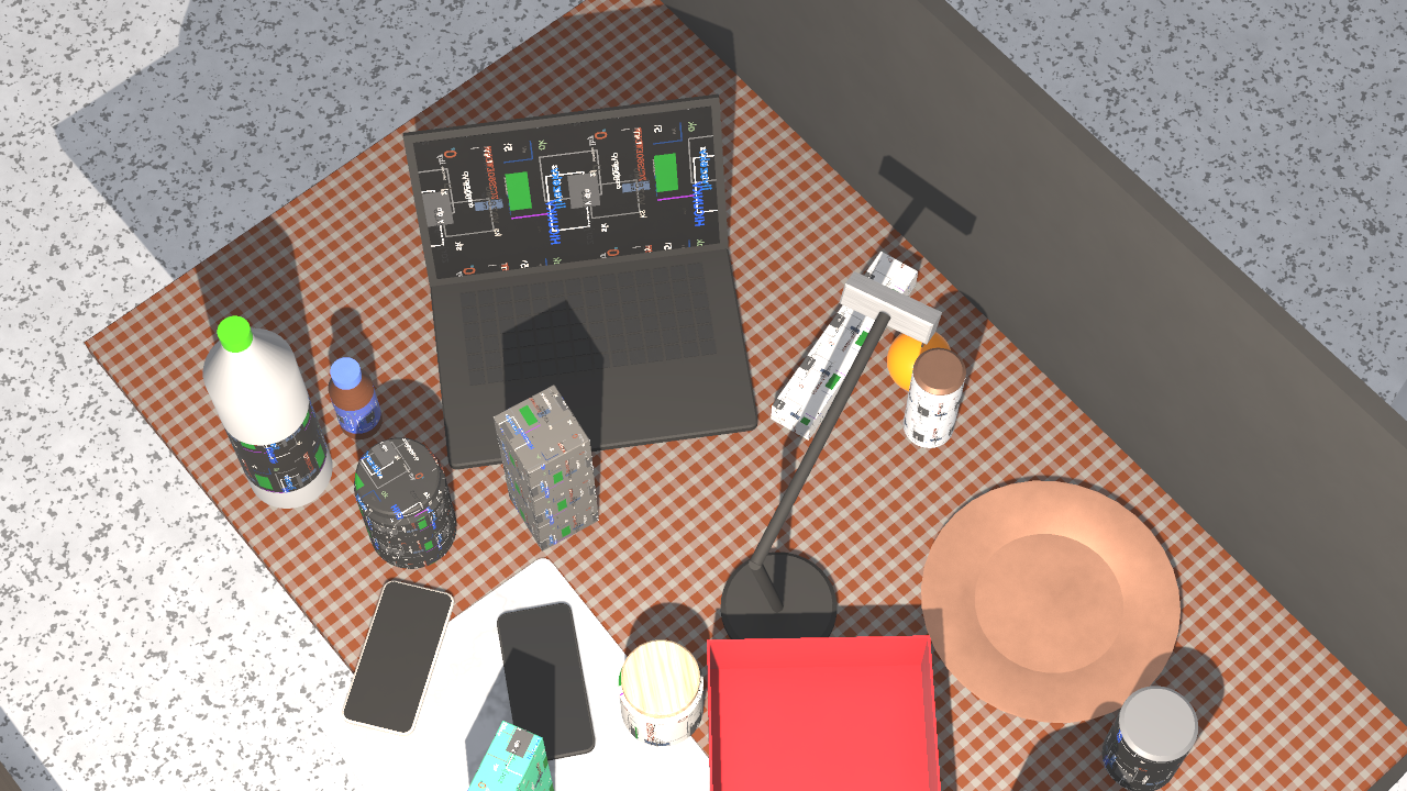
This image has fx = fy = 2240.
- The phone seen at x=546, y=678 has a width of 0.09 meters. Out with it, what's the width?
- 0.09 meters
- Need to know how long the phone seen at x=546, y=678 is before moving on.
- ~0.19 meters
